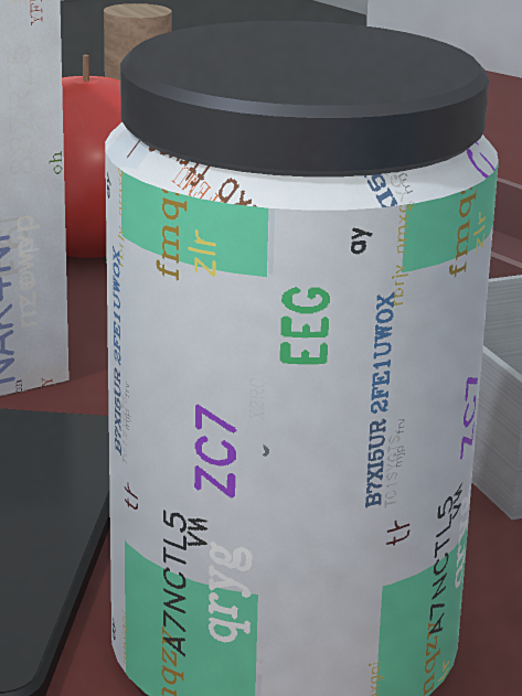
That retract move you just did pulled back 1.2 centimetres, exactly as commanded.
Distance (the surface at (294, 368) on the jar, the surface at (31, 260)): 21.9 centimetres
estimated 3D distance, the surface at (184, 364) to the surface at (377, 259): 4.8 centimetres
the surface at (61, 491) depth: 48 centimetres
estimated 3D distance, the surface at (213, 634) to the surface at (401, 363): 7.8 centimetres
